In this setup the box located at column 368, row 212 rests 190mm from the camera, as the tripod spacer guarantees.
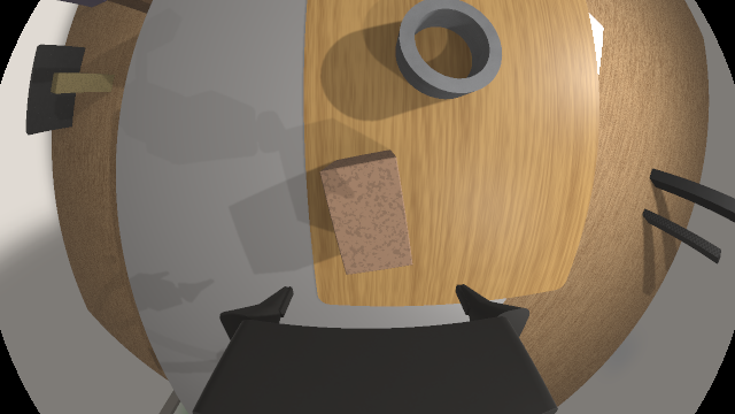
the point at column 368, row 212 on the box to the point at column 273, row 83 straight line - 181mm
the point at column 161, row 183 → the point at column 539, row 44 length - 558mm
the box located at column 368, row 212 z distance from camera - 190mm
